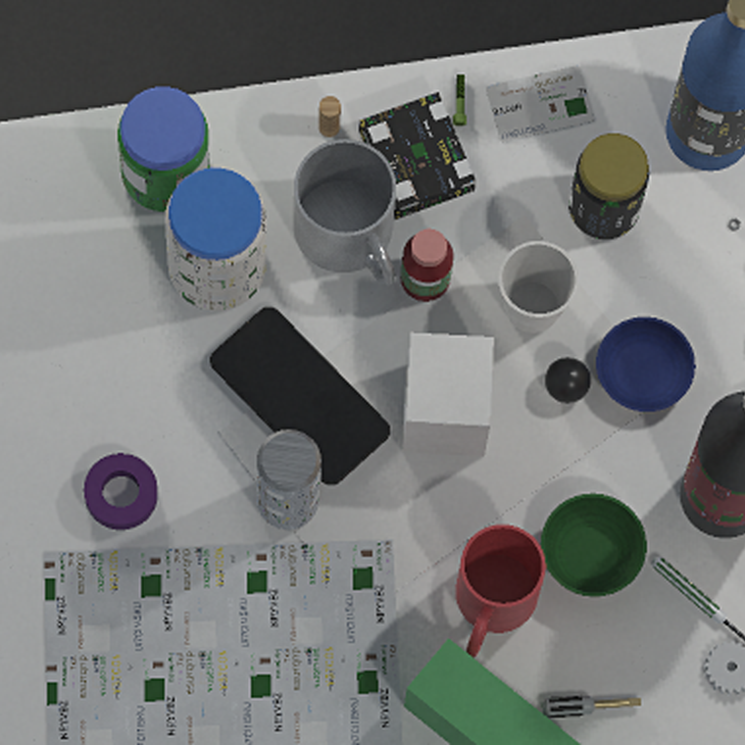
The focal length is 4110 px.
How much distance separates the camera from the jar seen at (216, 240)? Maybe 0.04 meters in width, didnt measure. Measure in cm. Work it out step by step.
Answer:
True size ≈ 8.2 cm
Edges: (167, 240), (265, 240)
Size in pixels = 265 − 167 = 98 px
Depth = focal length × true size / size in pixels = 4110 × 8.2 / 98 = 343.9 cm
